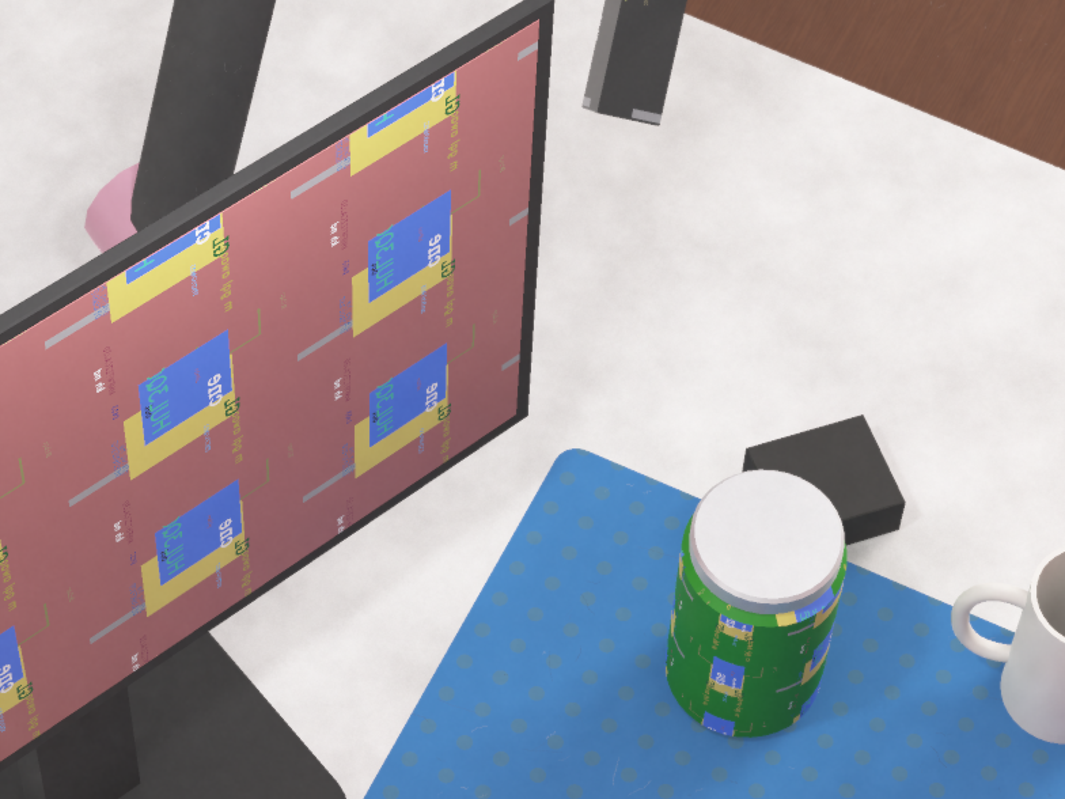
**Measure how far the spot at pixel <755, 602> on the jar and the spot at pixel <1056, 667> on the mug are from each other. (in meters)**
0.18 m.

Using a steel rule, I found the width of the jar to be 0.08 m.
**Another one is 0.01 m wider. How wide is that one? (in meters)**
0.09 m.

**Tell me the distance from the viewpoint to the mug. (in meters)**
1.62 m.

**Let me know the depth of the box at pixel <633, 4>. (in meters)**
1.79 m.

